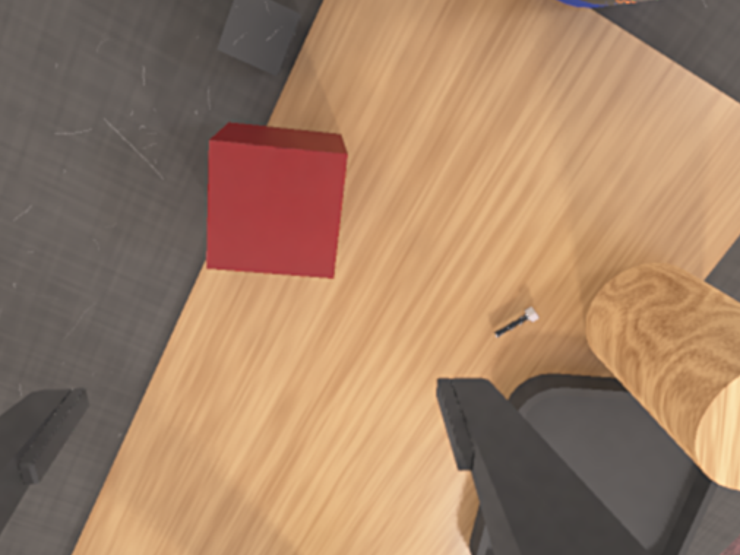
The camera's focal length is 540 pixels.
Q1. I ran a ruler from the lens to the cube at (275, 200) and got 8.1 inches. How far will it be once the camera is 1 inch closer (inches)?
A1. 7.1 inches

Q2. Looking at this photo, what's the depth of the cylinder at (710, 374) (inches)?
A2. 8.6 inches

